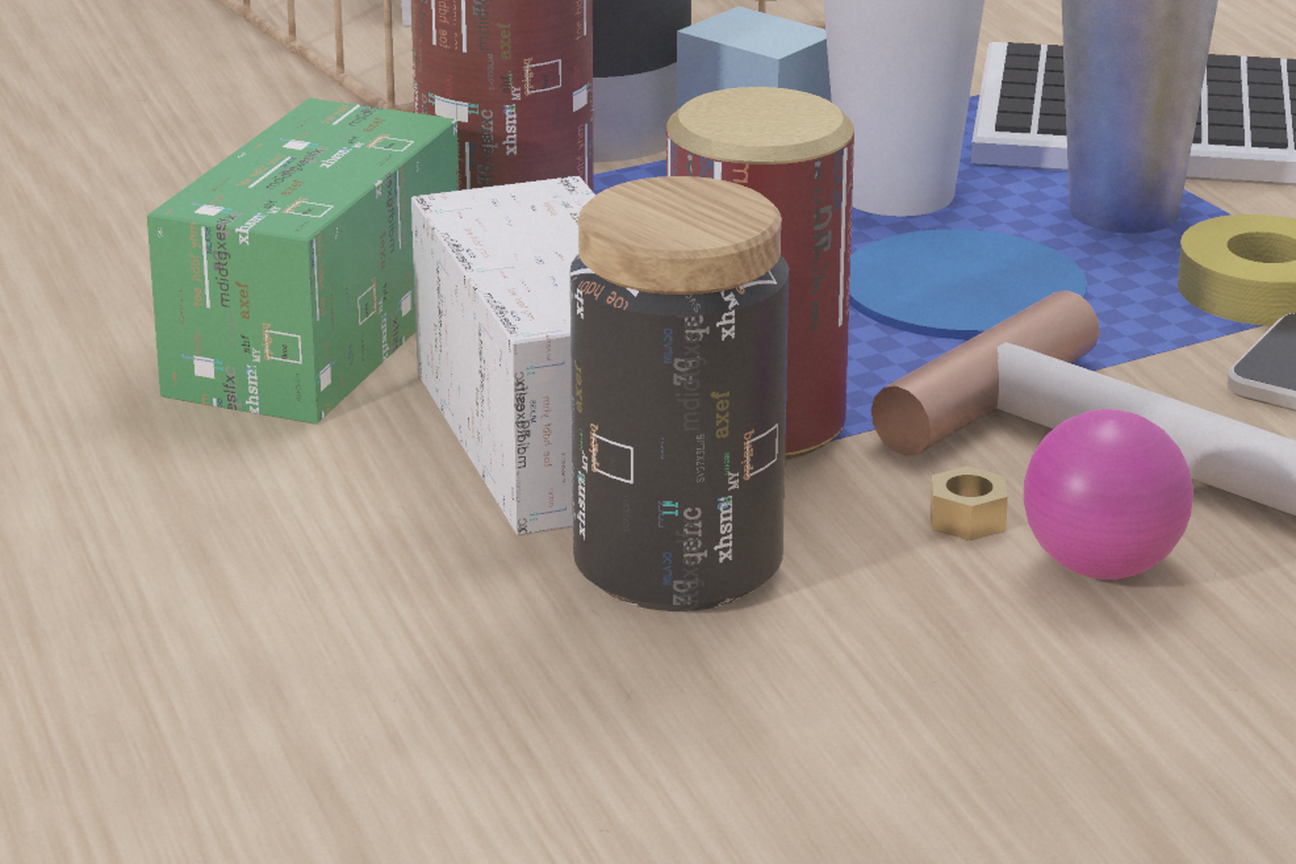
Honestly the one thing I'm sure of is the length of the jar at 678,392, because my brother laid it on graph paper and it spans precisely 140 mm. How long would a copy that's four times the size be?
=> That comes to 560 mm.
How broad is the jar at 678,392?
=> 68 mm wide.
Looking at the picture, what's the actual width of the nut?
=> 26 mm
